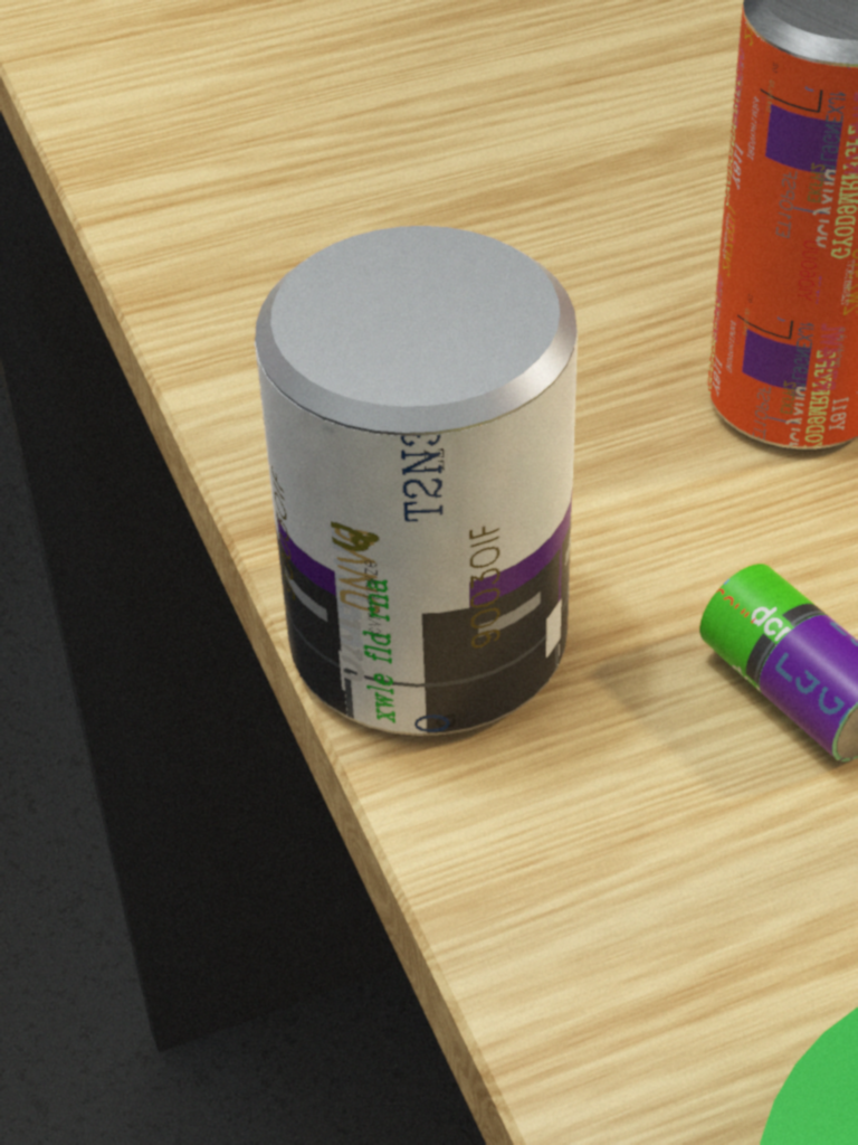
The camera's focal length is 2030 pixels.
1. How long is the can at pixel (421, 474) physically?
approximately 12.6 centimetres
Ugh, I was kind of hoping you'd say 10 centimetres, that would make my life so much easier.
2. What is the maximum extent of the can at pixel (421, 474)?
approximately 12.6 centimetres
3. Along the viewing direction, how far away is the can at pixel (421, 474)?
approximately 45 centimetres
